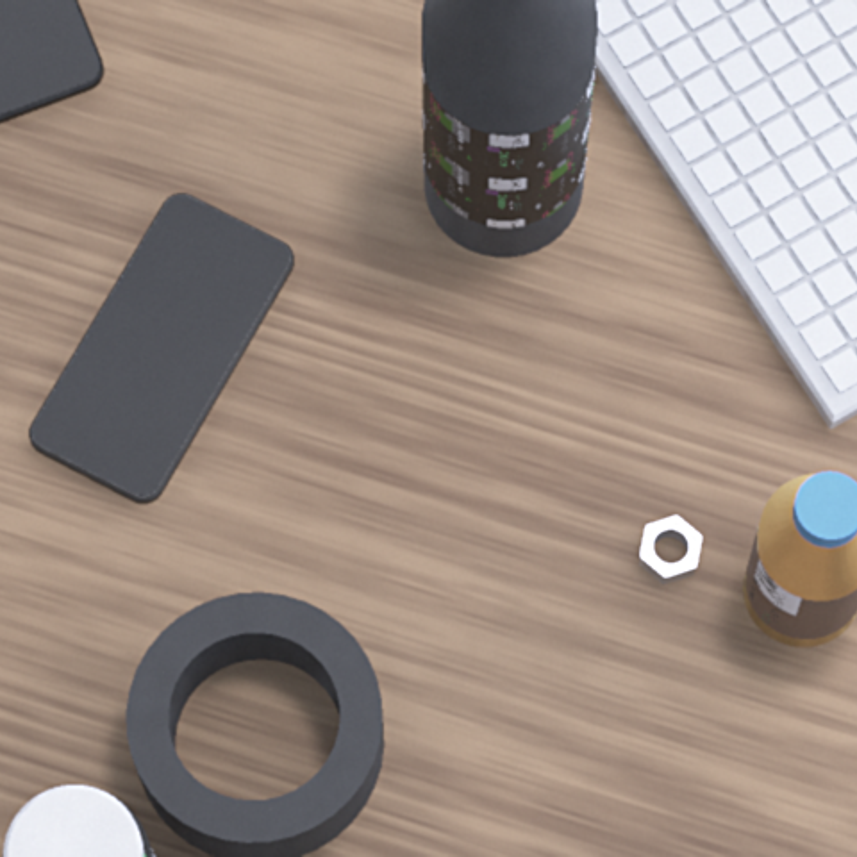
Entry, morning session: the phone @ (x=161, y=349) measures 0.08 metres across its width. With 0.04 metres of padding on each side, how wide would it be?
0.16 metres
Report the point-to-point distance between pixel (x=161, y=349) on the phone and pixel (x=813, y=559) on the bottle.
0.38 metres
